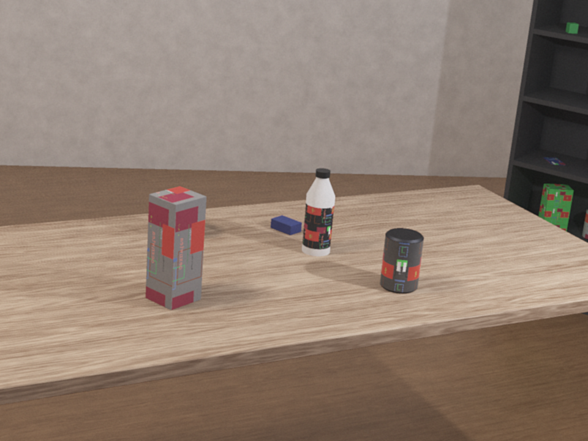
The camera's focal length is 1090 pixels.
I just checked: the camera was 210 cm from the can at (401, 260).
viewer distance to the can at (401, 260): 210 cm.
